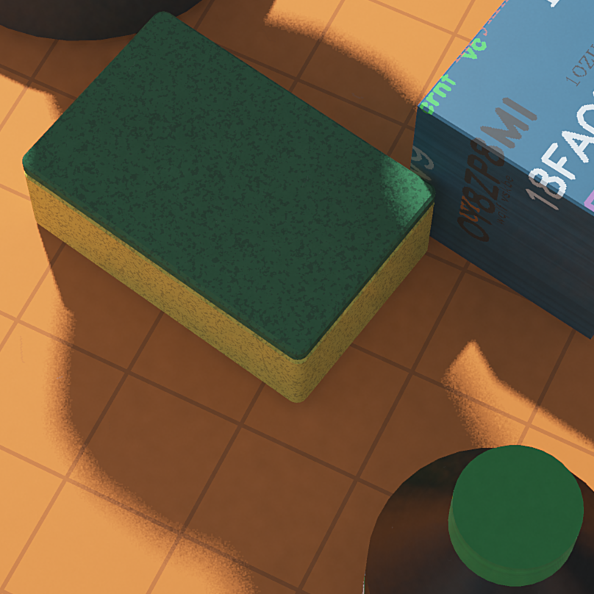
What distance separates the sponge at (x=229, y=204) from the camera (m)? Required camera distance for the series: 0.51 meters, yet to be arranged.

That's 0.634 meters.

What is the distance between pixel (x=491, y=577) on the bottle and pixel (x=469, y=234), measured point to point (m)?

Around 0.2 meters.

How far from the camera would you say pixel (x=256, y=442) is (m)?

About 0.643 meters from the camera.

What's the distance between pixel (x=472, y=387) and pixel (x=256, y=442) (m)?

I'd say 0.071 meters.

